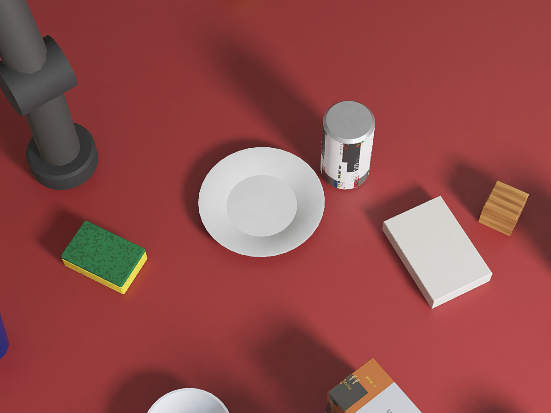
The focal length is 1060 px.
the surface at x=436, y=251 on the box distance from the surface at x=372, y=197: 4.9 in
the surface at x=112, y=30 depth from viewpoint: 61.5 in
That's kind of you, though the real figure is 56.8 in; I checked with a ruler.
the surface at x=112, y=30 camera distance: 56.8 in
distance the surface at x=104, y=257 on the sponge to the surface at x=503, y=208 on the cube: 18.7 in
